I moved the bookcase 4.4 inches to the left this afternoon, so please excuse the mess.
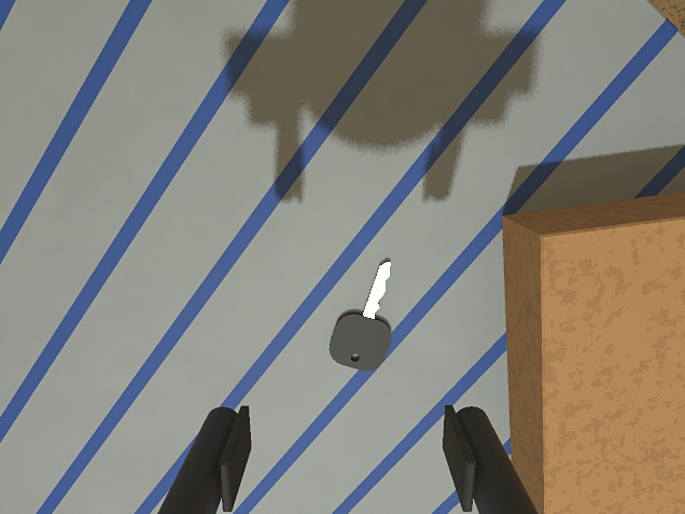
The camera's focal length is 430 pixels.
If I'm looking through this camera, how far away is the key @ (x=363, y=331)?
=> 7.7 inches
